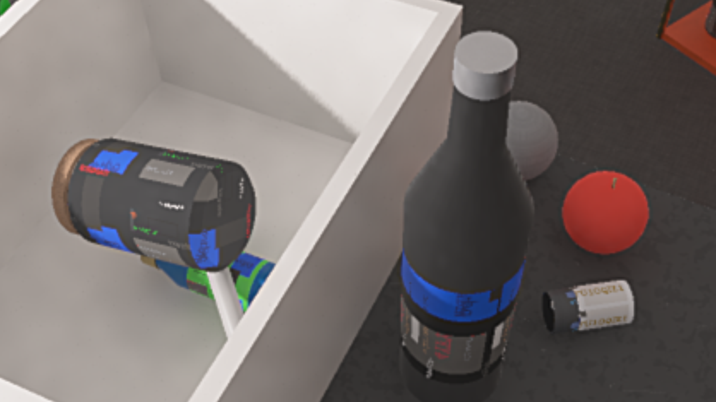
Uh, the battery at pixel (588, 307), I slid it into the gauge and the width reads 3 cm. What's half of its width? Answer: It works out to 1.5 cm.
